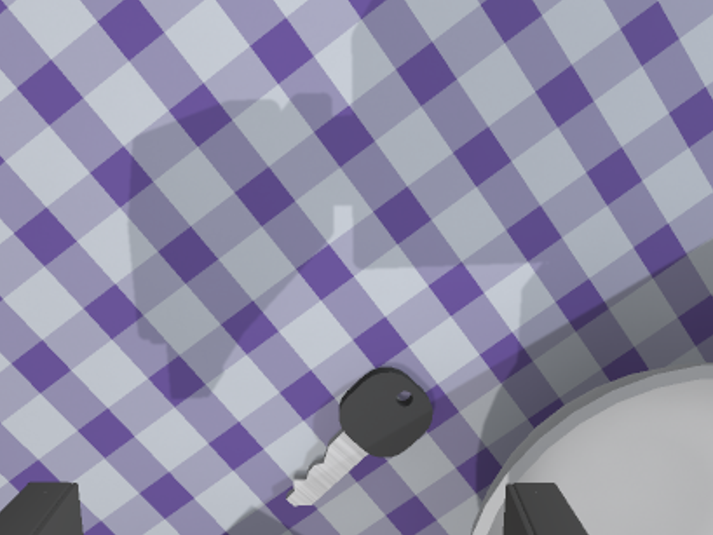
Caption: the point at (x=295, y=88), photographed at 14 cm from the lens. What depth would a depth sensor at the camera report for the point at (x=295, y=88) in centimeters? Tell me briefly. The point at (x=295, y=88) is at a depth of 14 cm.
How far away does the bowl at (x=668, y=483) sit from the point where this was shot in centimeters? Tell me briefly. The camera is separated from the bowl at (x=668, y=483) by 16.8 cm.
